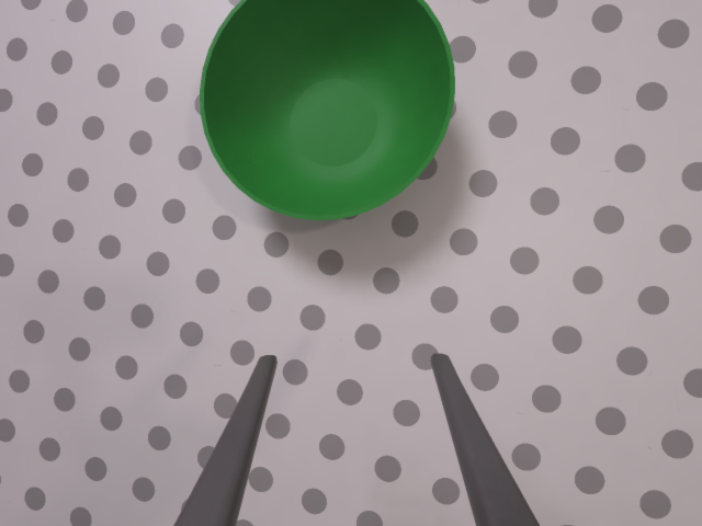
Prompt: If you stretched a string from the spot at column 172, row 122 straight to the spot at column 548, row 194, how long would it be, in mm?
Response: 313 mm

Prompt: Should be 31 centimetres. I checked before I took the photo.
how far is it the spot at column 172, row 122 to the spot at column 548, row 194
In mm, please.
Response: 310 mm

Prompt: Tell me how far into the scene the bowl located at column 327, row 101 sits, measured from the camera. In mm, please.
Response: 248 mm

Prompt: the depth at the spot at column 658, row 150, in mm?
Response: 228 mm

